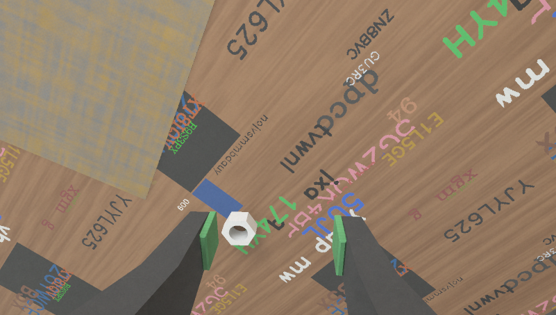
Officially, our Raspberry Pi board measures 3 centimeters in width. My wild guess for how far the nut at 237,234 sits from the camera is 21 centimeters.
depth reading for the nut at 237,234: 22 centimeters
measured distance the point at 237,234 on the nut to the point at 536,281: 21 centimeters
